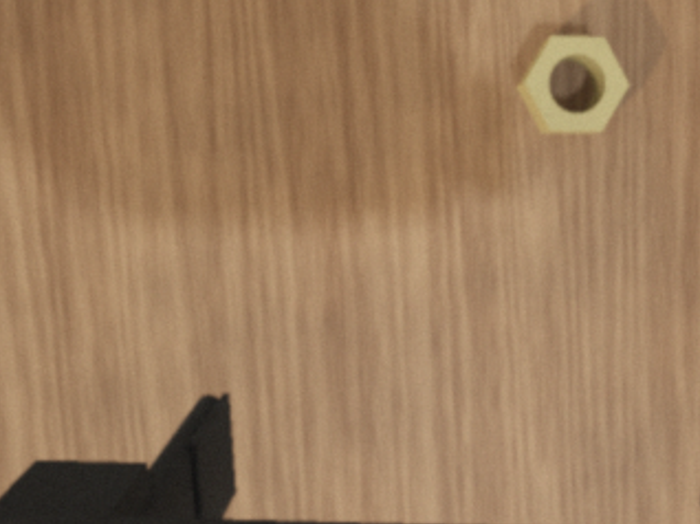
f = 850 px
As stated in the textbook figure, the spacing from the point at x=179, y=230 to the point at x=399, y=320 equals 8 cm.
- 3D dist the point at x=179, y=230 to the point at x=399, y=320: 8 cm
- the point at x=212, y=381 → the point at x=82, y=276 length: 6 cm
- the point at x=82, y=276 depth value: 30 cm
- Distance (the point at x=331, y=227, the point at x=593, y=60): 10 cm
